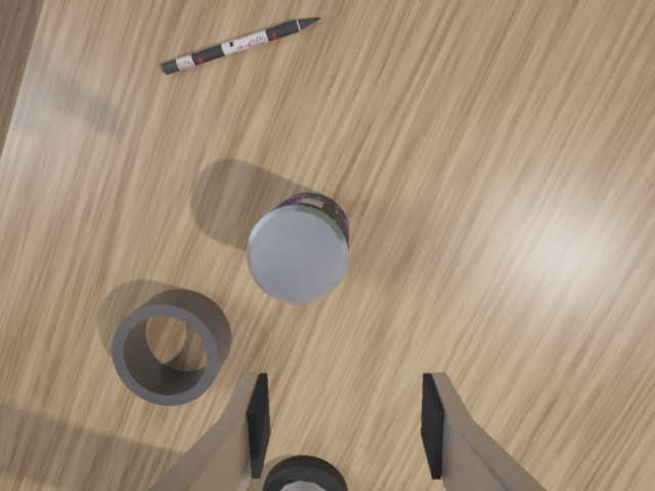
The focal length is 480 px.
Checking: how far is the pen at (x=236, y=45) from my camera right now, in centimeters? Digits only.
41.3
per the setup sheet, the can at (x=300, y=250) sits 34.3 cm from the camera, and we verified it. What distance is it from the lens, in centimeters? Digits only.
34.3
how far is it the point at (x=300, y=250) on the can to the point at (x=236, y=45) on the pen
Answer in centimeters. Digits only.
19.7
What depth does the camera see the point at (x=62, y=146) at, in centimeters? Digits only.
44.8
